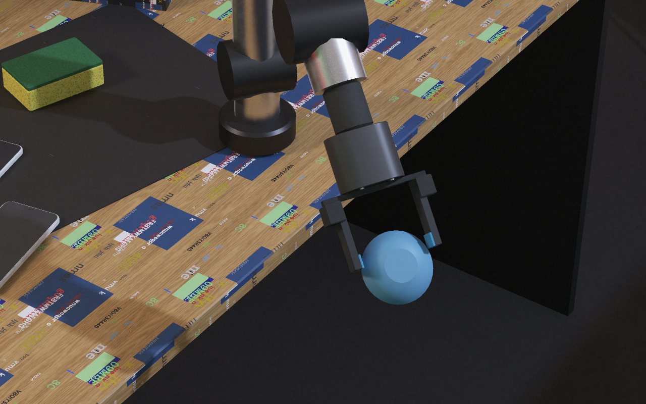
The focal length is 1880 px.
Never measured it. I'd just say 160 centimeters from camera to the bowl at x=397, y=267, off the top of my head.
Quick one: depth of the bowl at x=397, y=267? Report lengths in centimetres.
195 centimeters.
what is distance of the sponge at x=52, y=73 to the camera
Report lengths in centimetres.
245 centimeters.
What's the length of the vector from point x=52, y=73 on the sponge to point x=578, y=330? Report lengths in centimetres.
111 centimeters.
